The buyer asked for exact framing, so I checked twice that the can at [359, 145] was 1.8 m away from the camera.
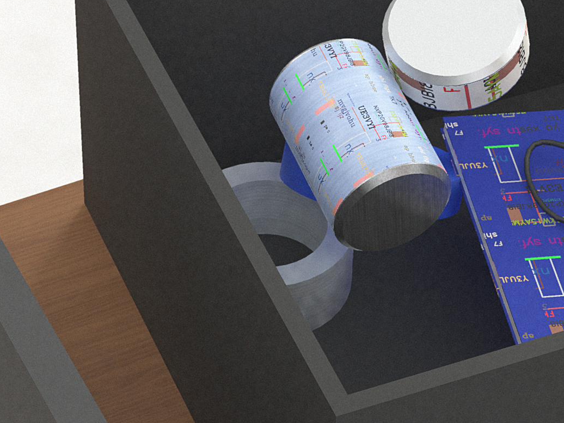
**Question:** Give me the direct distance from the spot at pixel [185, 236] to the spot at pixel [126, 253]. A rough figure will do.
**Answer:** approximately 0.2 m

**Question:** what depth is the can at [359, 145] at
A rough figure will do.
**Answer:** 1.8 m

